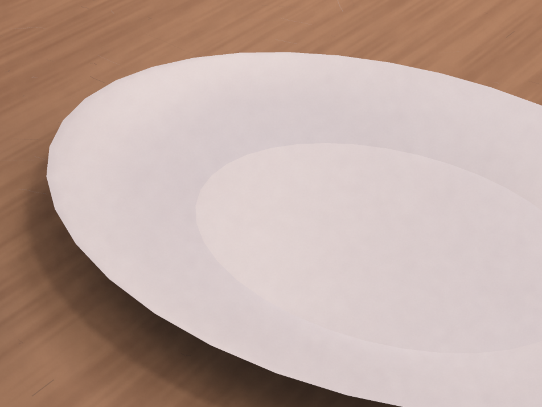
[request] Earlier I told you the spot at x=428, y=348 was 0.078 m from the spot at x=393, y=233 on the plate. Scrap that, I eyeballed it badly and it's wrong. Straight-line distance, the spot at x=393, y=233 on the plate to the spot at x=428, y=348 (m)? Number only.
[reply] 0.067
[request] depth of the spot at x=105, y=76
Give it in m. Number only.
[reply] 0.651
